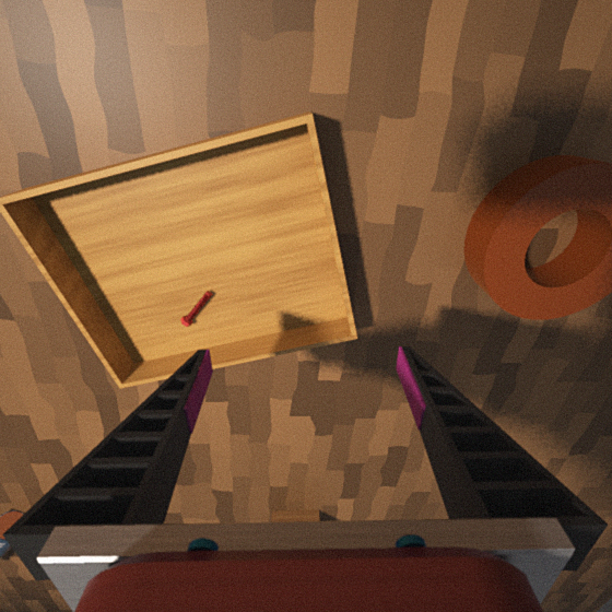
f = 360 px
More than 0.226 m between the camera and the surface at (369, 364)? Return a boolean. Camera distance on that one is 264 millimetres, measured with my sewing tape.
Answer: True
